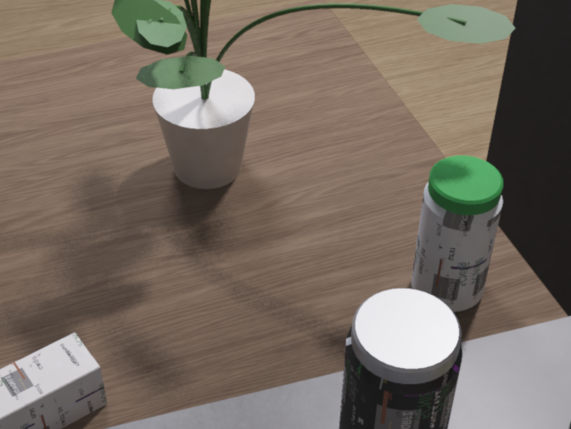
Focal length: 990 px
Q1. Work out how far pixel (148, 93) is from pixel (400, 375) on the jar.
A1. ~0.517 metres

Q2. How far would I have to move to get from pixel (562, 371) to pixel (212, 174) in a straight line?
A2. It comes to 0.349 metres.

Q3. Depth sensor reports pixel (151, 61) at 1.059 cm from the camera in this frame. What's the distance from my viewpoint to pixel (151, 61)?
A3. I think there's been a mix-up: it looks like 1.059 metres, not 1.059 cm.

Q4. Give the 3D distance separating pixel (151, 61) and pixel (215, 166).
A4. About 0.224 metres.

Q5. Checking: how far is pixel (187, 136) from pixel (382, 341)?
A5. Around 0.319 metres.

